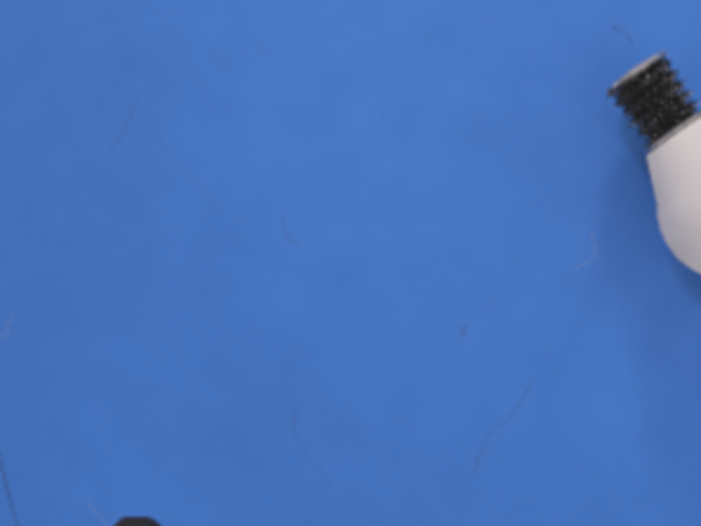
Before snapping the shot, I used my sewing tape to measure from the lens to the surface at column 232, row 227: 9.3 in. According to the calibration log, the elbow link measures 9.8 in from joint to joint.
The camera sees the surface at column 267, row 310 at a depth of 9.3 in.
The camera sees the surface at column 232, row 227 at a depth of 9.3 in.
